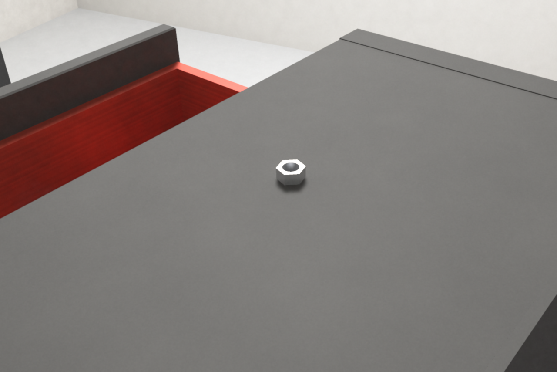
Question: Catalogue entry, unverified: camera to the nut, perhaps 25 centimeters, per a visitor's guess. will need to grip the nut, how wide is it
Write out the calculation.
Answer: Distance from the camera ≈ 23.6 cm
Edge pixels: (276, 173), (305, 171)
Apparent span = √((305 - 276)² + (173 - 171)²) = 29 px
Focal length ≈ 630 px
Physical span = distance from the camera · apparent span / focal length = 23.6 · 29 / 630 = 1.1 cm
